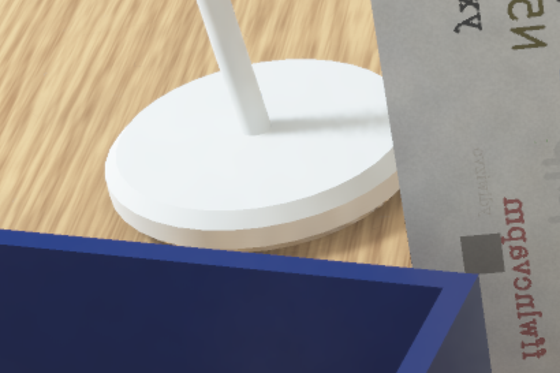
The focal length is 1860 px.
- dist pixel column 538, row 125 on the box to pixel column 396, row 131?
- 3.4 cm
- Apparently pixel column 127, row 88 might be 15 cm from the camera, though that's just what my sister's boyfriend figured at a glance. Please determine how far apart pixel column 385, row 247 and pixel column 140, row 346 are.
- 20.2 cm
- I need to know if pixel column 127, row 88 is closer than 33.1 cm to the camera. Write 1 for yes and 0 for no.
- 0
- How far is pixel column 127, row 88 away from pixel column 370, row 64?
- 10.3 cm
